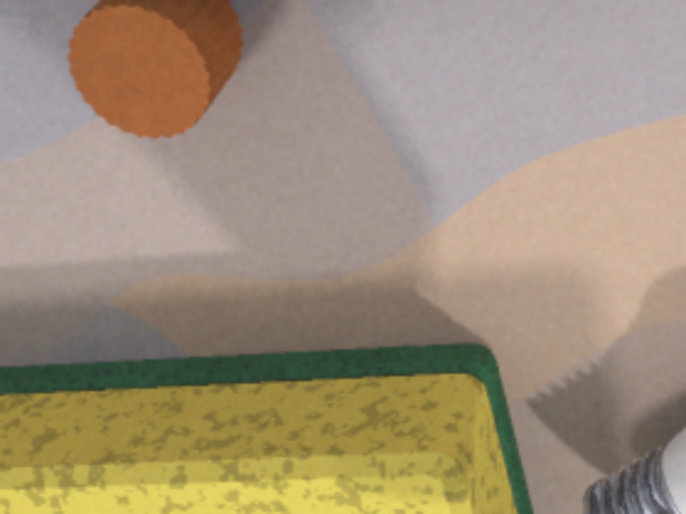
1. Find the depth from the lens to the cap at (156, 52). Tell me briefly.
The cap at (156, 52) sits 19.3 centimeters from the camera.
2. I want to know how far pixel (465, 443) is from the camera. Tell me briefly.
In camera coordinates, pixel (465, 443) has a depth of 20.3 centimeters.
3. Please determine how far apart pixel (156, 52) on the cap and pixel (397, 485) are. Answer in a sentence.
A string stretched from pixel (156, 52) on the cap to pixel (397, 485) would measure 5.9 centimeters.
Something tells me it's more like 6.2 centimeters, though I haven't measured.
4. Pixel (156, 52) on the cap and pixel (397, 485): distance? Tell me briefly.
Straight-line distance, pixel (156, 52) on the cap to pixel (397, 485): 5.9 centimeters.
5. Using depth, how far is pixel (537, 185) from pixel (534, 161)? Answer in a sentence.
Taking depth into account, pixel (537, 185) and pixel (534, 161) are 0.3 centimeters apart.
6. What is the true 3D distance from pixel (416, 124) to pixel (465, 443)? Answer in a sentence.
In the real scene, pixel (416, 124) and pixel (465, 443) are separated by 4 centimeters, point to point.
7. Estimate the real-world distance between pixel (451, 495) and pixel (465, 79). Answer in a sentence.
In the real scene, pixel (451, 495) and pixel (465, 79) are separated by 5.1 centimeters, point to point.
